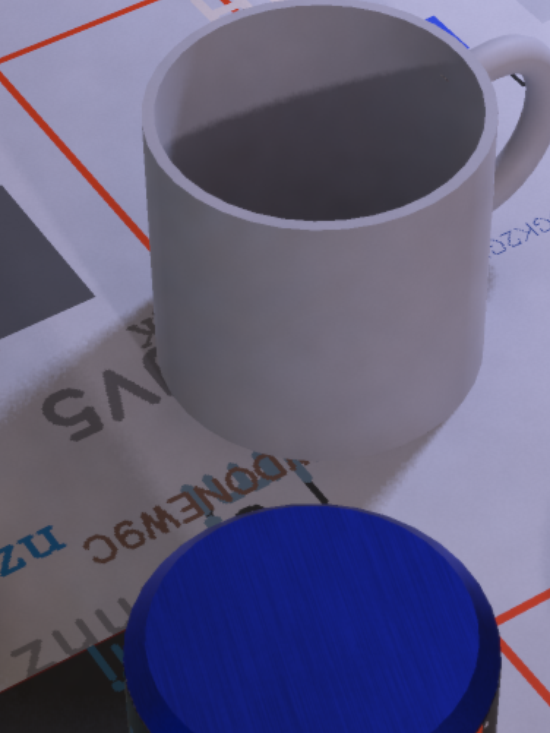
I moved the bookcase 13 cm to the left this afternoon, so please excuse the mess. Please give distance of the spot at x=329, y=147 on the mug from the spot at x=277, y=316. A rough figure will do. roughly 8 cm
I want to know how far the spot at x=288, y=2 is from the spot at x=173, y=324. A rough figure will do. roughly 9 cm
